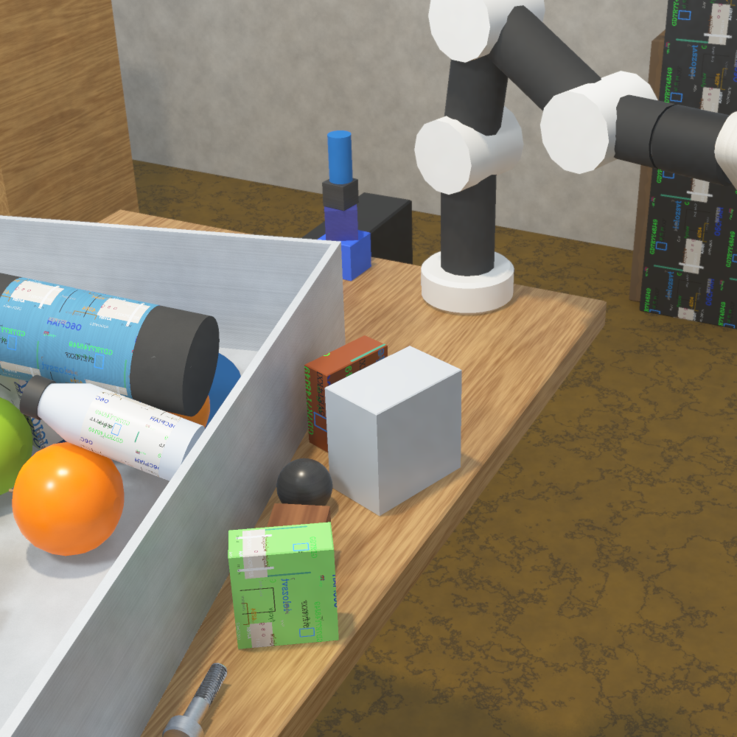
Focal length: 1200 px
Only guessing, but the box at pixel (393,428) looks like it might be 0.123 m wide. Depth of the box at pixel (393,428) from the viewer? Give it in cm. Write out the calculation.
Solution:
True span ~ 10.7 cm
Edges: (327, 434), (461, 427)
Apparent span = sqrt((461 - 327)**2 + (434 - 427)**2) = 134 px
Depth = focal length * true span / apparent span = 1200 * 10.7 / 134 = 95.8 cm
